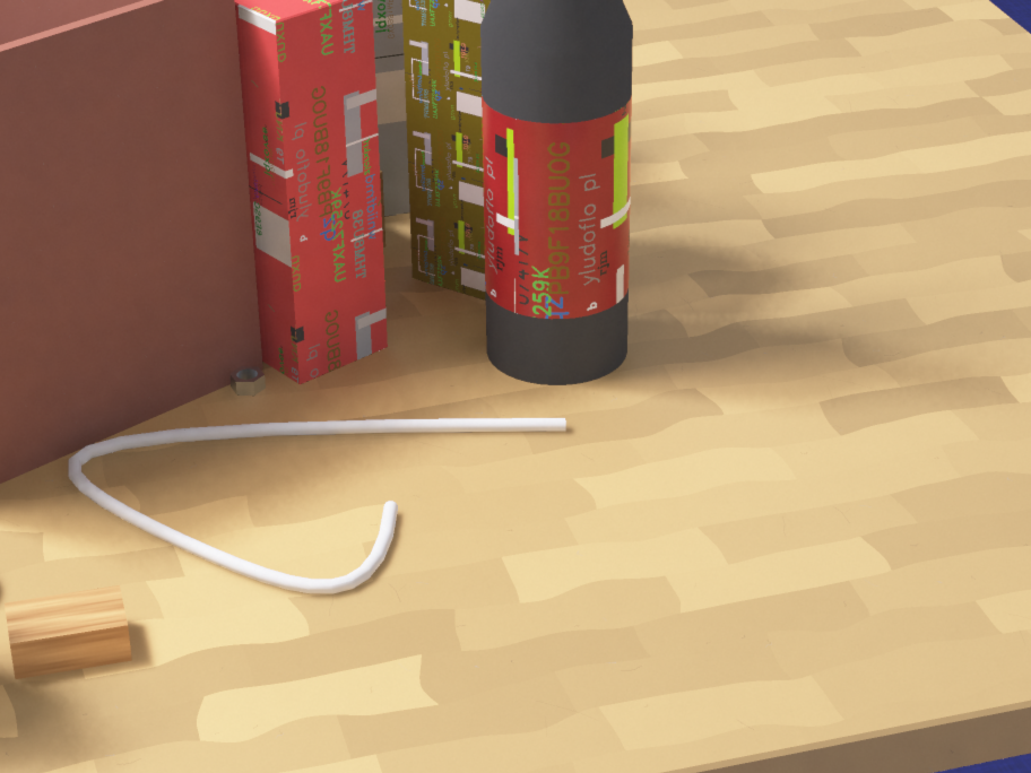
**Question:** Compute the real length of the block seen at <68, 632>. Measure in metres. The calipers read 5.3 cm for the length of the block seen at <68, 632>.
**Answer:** 0.053 m

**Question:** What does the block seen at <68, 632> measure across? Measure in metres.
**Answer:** around 0.037 m

